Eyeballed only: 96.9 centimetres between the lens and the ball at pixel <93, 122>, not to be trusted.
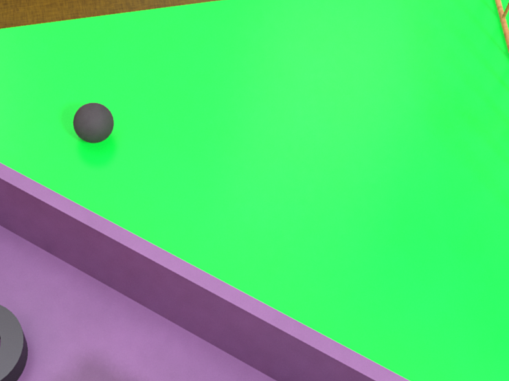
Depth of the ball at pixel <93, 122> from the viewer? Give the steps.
True size ≈ 3.0 cm
Edge pixels: (73, 122), (113, 122)
Size in pixels = 113 − 73 = 40 px
Focal length ≈ 800 px
Distance = focal length × true size ÷ size in pixels = 800 × 3.0 ÷ 40 = 60.0 cm
